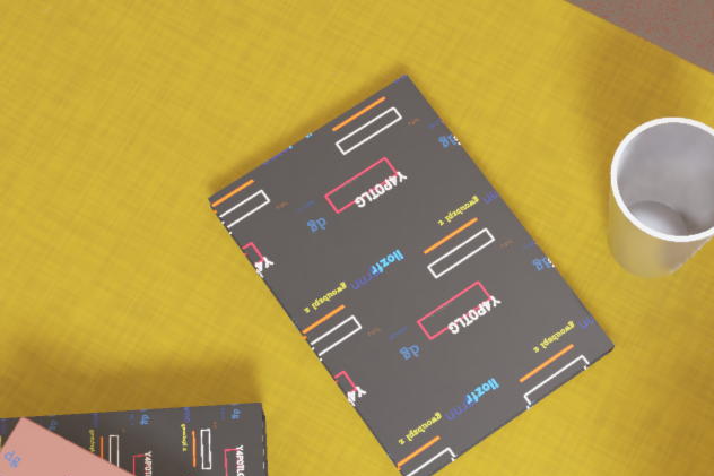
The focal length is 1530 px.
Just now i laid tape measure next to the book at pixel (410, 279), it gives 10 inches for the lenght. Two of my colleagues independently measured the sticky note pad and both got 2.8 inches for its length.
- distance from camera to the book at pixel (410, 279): 42 inches
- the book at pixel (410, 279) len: 10 inches
